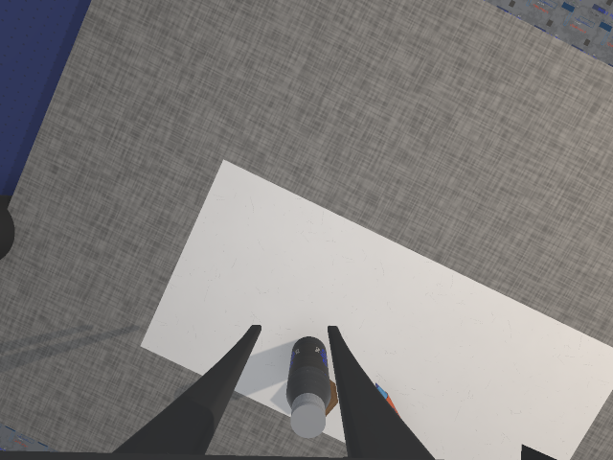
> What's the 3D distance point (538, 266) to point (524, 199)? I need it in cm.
8.4 centimetres
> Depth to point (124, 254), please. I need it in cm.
29.2 centimetres
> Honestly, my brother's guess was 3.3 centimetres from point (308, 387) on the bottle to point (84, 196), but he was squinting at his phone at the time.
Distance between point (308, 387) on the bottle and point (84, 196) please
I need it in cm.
34.1 centimetres
